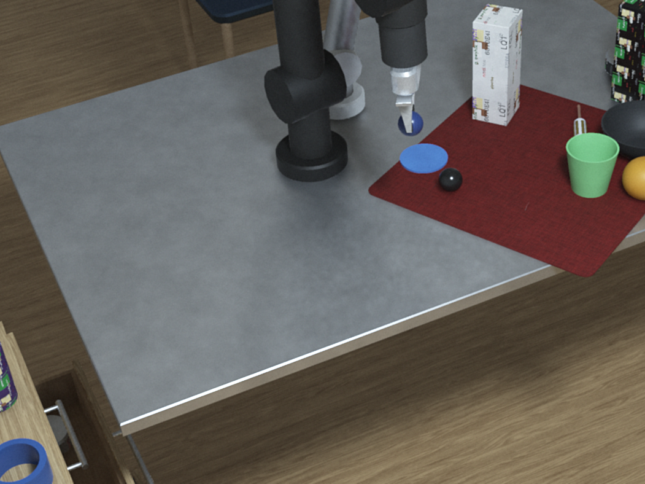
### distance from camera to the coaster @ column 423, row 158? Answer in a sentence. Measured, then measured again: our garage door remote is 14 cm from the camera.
The distance from the camera to the coaster @ column 423, row 158 is 223 cm.

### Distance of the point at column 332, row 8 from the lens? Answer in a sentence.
The distance between the lens and the point at column 332, row 8 is 225 cm.

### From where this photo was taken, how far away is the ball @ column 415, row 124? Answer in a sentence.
The ball @ column 415, row 124 is at a depth of 188 cm.

